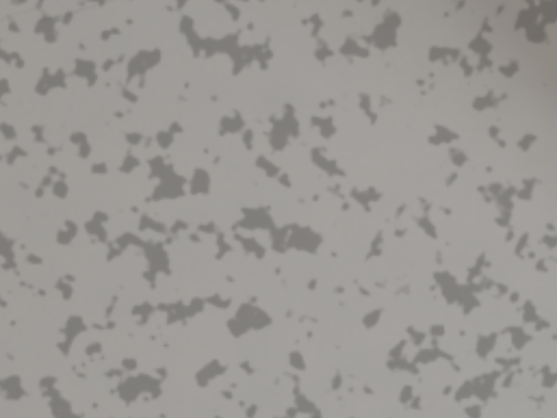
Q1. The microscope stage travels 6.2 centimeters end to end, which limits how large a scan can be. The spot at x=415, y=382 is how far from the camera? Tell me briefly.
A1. Its depth is about 21.8 centimeters.

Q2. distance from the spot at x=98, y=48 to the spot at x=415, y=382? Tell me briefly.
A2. It's about 8.6 centimeters.

